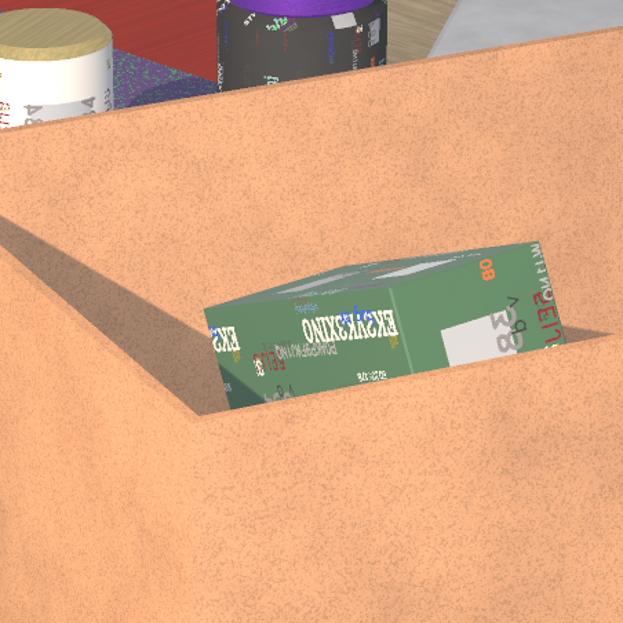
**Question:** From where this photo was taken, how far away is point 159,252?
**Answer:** approximately 1.83 metres

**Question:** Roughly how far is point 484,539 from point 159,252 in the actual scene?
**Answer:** approximately 0.3 metres

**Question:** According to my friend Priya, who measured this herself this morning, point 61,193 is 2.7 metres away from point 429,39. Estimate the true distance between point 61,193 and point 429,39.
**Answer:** 2.7 metres

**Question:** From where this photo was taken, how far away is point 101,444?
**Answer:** approximately 1.62 metres

